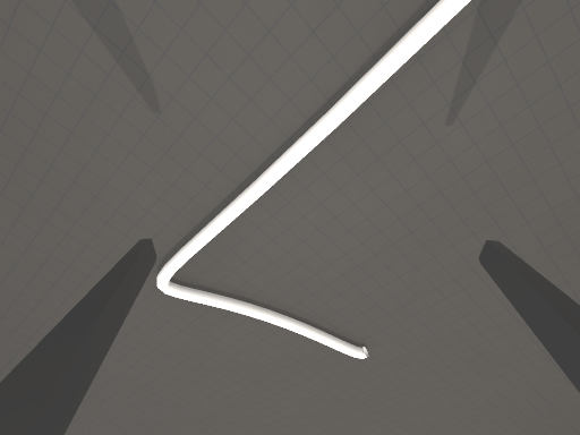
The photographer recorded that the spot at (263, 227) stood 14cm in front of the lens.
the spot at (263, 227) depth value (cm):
14
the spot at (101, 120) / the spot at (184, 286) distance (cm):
8.9
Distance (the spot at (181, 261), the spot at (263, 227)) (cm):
4.3
